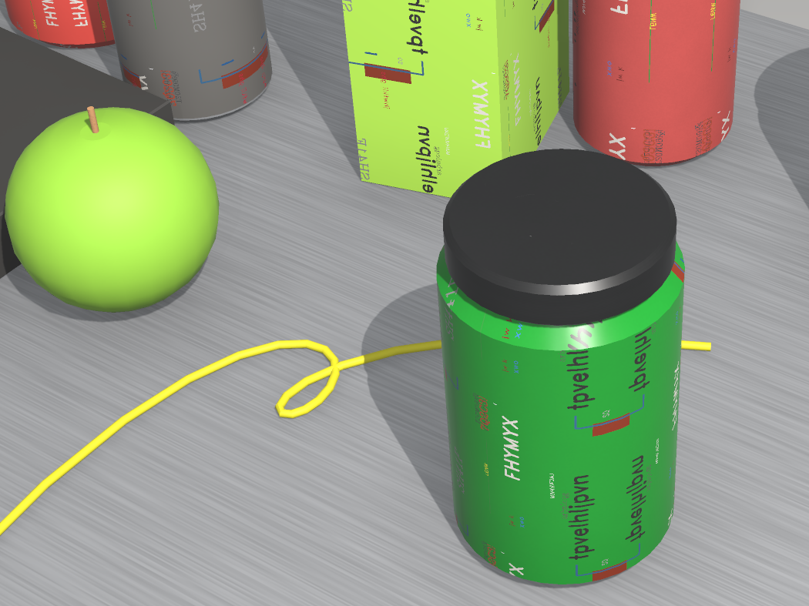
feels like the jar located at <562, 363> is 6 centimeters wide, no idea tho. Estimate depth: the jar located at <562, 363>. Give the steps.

Real span ≈ 7.1 cm
Opposite edges: (443, 366), (679, 366)
Span in pixels = 679 - 443 = 236 px
Focal length ≈ 1760 px
Distance = focal length × real span / span in pixels = 1760 × 7.1 / 236 = 52.9 cm
